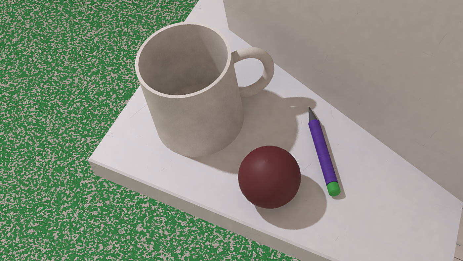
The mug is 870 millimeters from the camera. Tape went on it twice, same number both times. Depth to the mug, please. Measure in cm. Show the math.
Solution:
Distance = 87.0 cm (your figure)
There's nothing to calculate: the depth is 87.0 cm.
